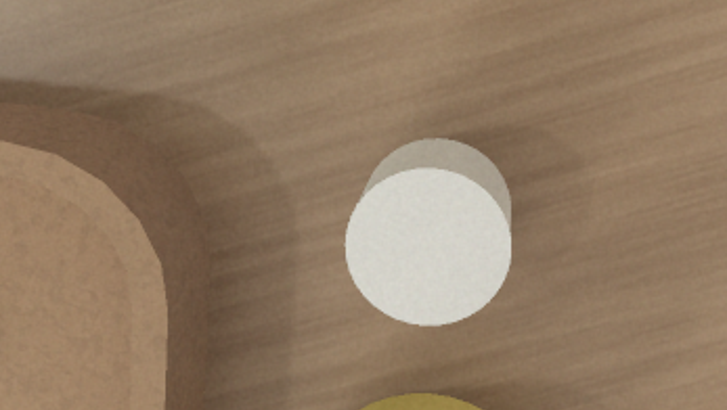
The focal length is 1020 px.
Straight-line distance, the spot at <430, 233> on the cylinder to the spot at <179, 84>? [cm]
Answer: Straight line: 6.1 cm.
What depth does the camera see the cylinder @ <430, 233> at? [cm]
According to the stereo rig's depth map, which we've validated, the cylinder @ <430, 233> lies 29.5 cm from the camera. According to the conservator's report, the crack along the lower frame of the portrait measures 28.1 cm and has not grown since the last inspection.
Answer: Depth: 29.5 cm.
